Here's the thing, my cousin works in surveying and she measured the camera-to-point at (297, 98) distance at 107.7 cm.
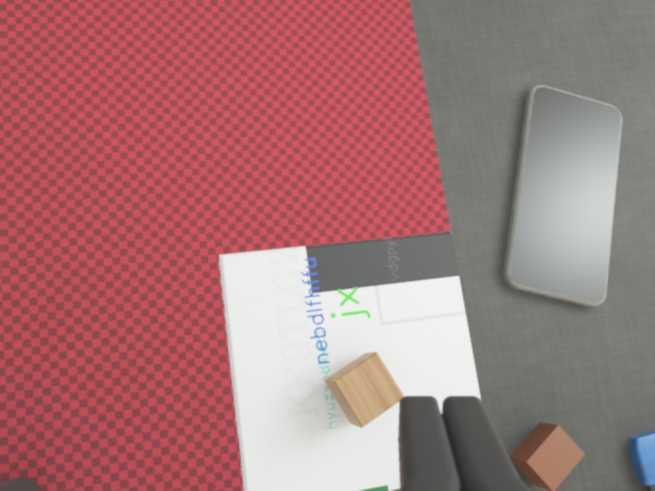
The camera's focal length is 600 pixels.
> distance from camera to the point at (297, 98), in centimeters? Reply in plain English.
The camera is separated from the point at (297, 98) by 107.7 cm.
